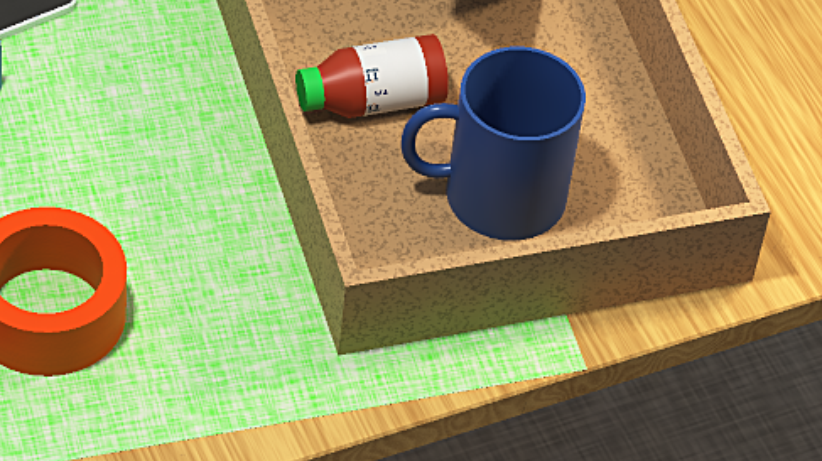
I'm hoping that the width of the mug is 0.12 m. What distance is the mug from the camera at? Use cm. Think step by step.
Actual size ≈ 12.4 cm
Endpoints: (449, 202), (580, 80)
Apparent size = sqrt((580 - 449)^2 + (202 - 80)^2) = 179 px
Focal length ≈ 3330 px
Distance = focal length * actual size / apparent size = 3330 * 12.4 / 179 = 230.7 cm
